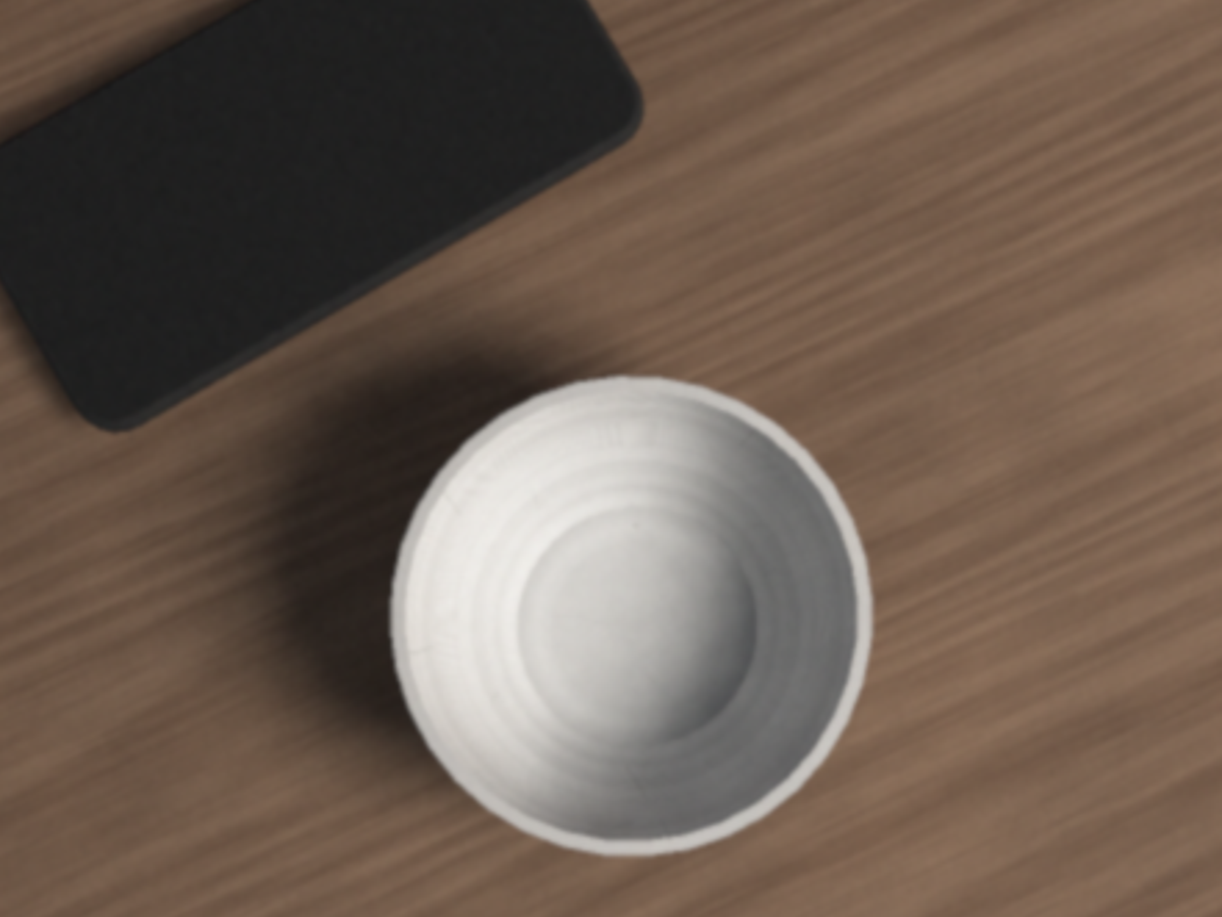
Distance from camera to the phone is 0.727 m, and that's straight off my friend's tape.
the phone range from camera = 0.727 m.
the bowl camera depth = 0.725 m.
